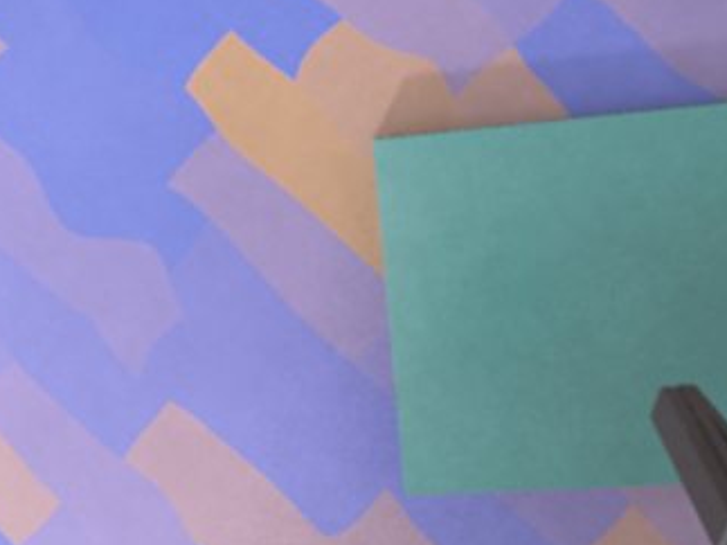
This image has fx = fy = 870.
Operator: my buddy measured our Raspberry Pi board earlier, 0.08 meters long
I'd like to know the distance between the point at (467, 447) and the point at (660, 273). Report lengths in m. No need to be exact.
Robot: 0.06
